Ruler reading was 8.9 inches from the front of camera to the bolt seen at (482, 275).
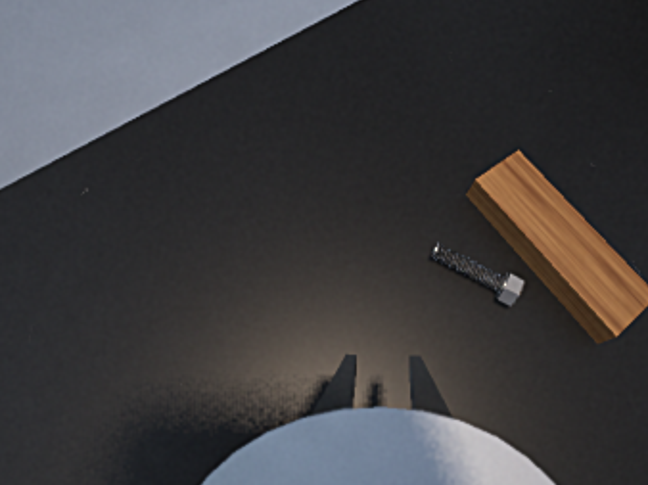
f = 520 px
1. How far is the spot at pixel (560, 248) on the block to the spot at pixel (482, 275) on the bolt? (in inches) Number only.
1.5
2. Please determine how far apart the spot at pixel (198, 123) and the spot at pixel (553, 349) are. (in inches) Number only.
7.7
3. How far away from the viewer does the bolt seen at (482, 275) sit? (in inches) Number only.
8.9
